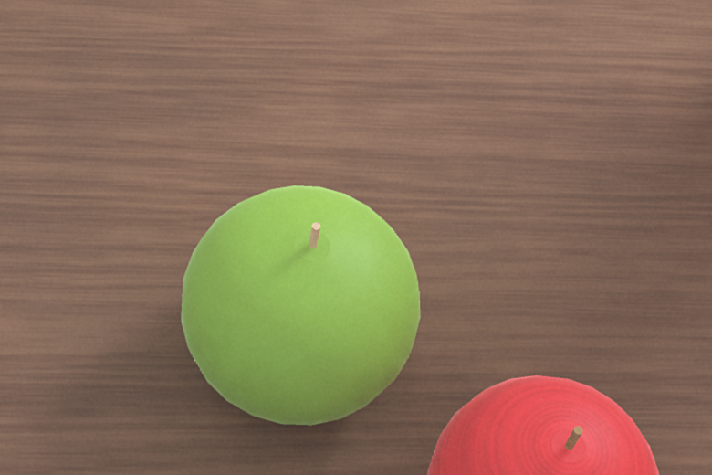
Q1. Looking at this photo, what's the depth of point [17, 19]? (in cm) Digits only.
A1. 54

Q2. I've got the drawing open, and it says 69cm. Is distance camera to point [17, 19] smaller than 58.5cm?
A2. No.

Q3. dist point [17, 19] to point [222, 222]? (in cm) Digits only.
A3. 19.7

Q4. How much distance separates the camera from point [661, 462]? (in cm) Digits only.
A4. 60.6

